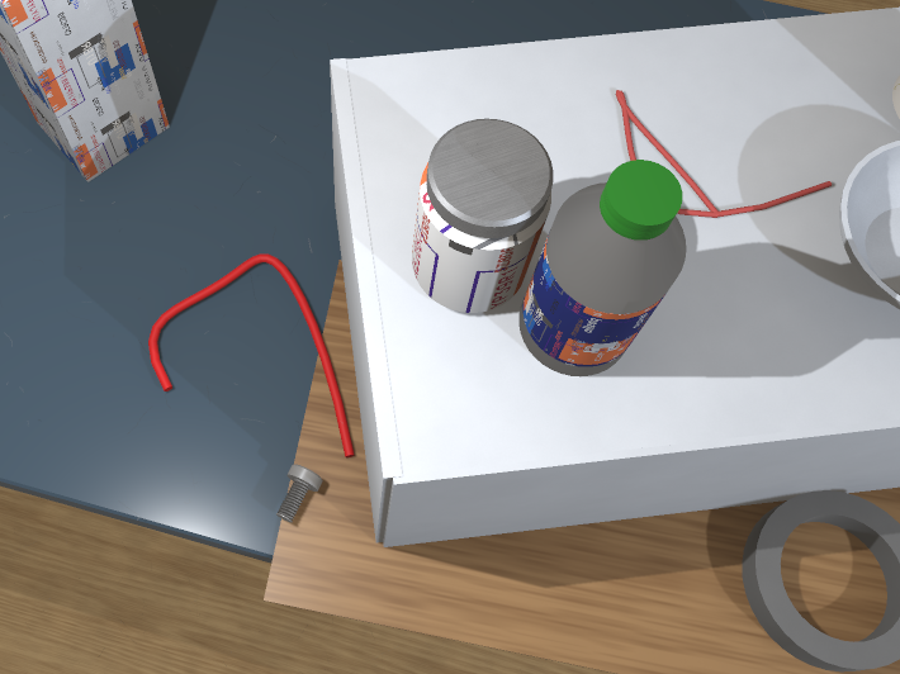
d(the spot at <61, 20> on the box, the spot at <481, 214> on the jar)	33 cm
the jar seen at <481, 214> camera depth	44 cm
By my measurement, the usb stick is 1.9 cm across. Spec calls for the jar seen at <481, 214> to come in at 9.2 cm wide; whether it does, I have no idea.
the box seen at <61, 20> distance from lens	62.7 cm
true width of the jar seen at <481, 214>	5.8 cm
